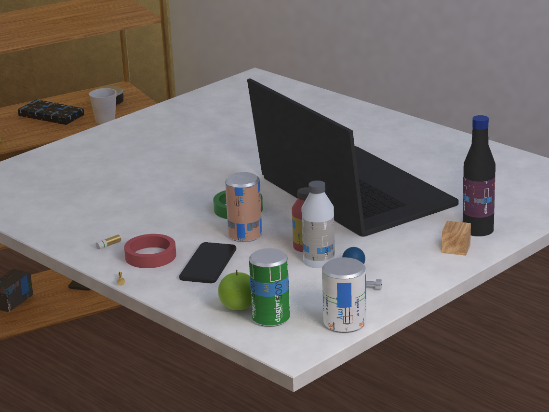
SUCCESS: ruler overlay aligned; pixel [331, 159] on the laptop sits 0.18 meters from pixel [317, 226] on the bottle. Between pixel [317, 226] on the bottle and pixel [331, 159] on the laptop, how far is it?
0.18 meters
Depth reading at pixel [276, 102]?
2.8 meters
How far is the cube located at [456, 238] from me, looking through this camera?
2.62 meters
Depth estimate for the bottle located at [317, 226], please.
2.57 meters
